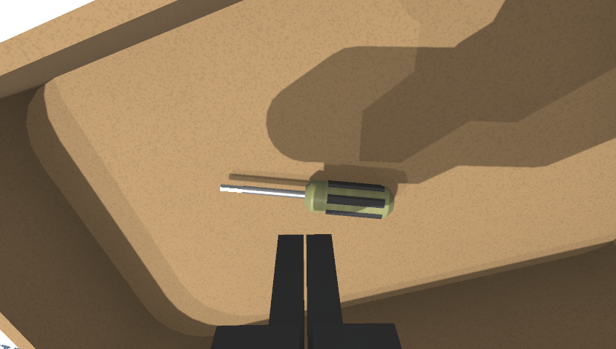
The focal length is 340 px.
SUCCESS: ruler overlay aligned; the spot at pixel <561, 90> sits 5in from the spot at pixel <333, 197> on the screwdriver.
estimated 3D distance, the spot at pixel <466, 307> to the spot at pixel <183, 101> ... 8in
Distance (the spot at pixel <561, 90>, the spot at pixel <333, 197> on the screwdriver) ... 5in
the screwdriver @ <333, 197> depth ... 7in
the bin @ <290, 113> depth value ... 7in
